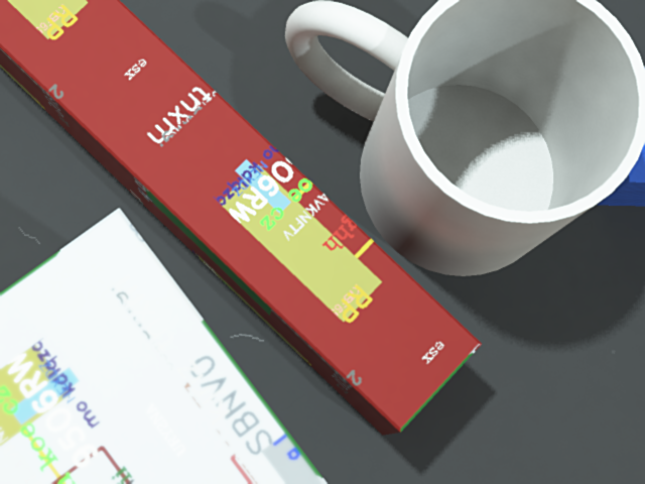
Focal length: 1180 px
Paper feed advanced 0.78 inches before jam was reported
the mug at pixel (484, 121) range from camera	16 inches.
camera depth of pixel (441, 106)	16 inches.
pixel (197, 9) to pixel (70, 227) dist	3 inches.
